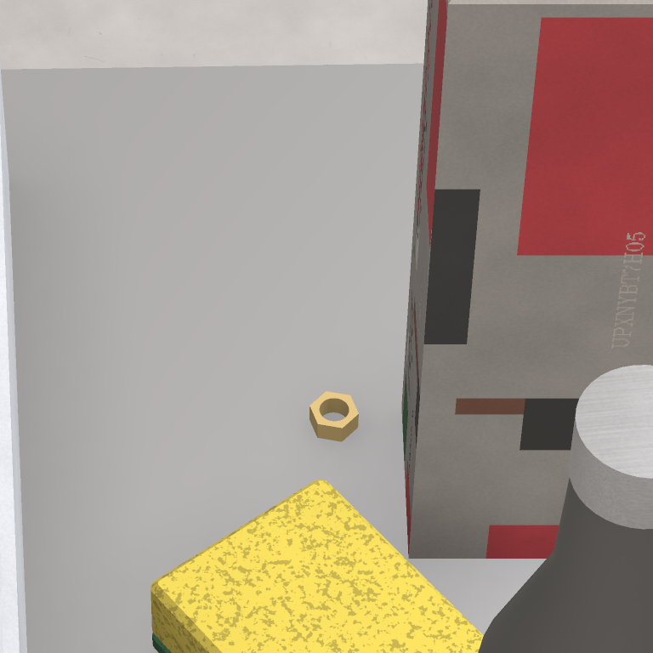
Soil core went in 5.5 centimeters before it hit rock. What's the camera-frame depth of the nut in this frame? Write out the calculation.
Physical size ≈ 1.5 cm
Opposite edges: (309, 412), (358, 420)
Apparent size = √((358 - 309)² + (420 - 412)²) = 50 px
Focal length ≈ 3190 px
Depth = focal length × physical size / apparent size = 3190 × 1.5 / 50 = 95.7 cm
